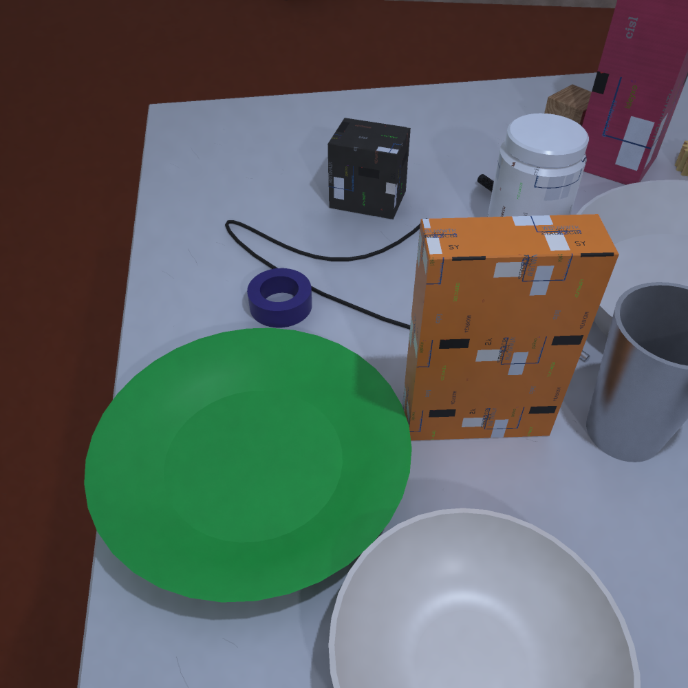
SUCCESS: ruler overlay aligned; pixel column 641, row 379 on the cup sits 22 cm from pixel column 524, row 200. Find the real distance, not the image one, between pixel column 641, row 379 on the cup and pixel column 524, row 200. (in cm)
22 cm

